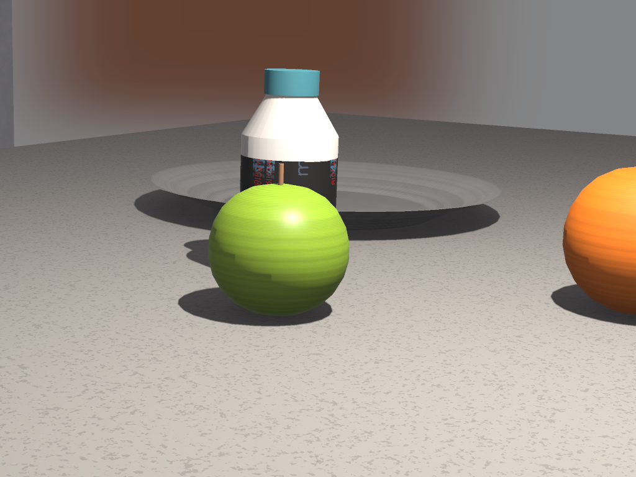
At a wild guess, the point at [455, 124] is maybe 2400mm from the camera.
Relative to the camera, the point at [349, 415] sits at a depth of 406mm.
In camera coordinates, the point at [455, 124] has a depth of 1645mm.
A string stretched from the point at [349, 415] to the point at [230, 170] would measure 542mm.
